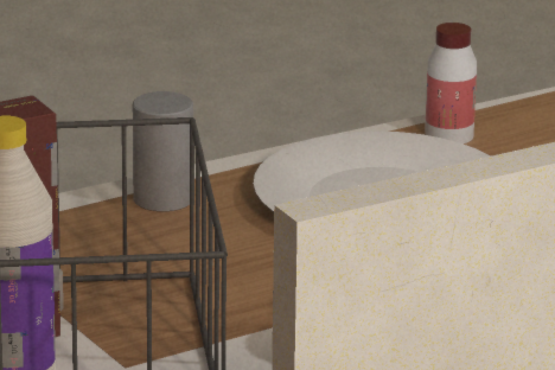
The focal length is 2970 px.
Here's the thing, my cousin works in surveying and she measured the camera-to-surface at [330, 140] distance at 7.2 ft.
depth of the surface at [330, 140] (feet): 7.2
